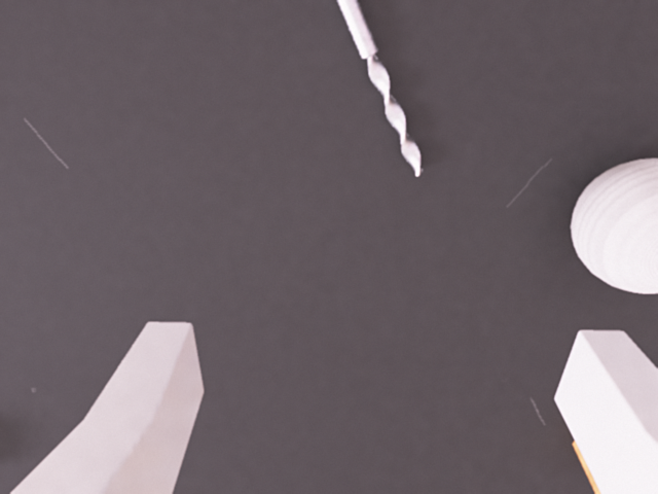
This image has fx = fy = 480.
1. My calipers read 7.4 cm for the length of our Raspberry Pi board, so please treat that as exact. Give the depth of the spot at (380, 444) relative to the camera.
22.8 cm.
